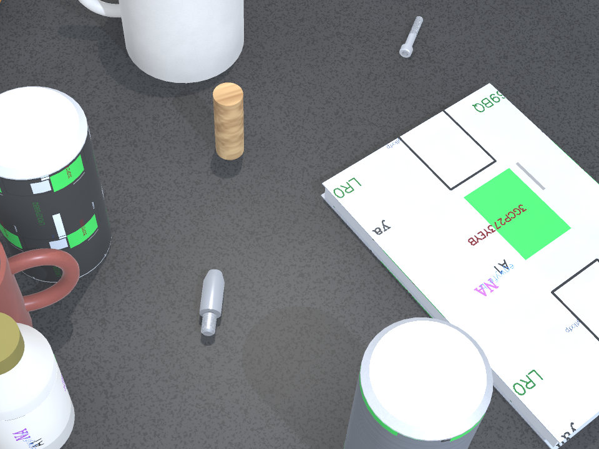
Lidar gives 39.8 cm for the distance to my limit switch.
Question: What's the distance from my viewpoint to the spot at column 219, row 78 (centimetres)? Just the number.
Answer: 75.1

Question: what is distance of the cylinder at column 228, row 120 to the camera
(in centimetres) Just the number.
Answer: 67.4

